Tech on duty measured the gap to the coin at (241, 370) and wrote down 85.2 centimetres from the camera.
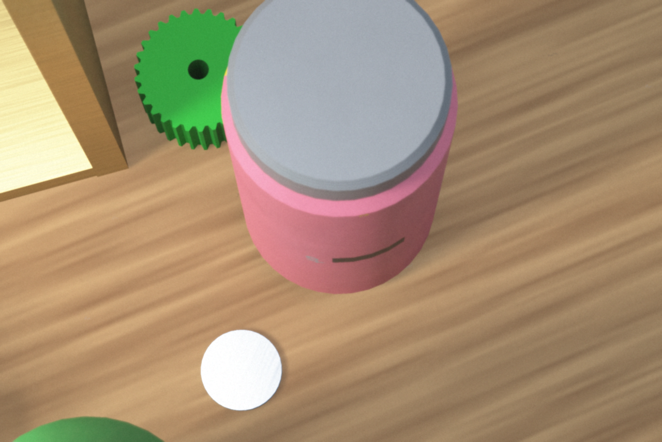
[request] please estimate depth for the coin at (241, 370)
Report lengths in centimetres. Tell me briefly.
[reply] It's 85.2 centimetres away.
